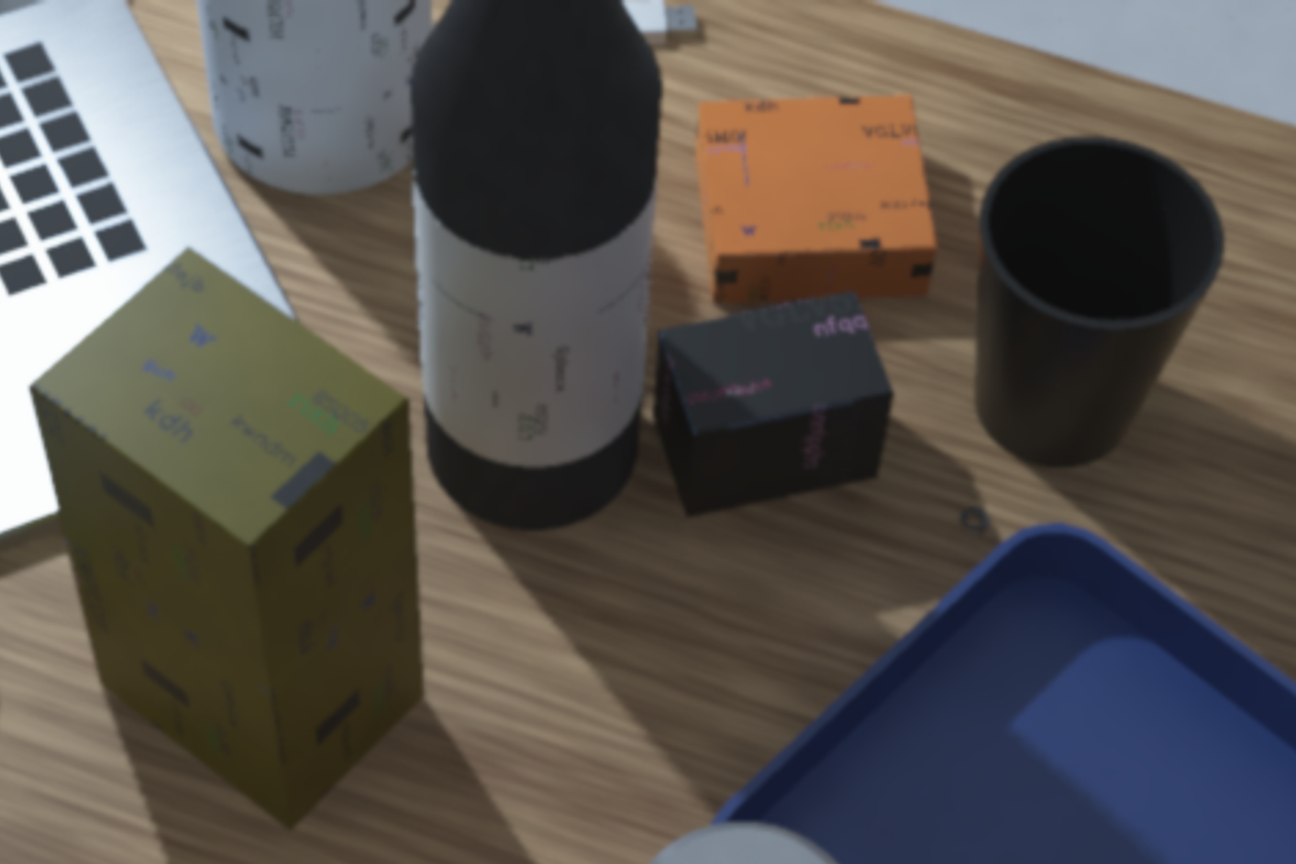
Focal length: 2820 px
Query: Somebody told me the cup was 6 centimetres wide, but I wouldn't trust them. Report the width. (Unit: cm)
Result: About 7.4 centimetres
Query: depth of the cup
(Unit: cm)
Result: About 99.8 centimetres
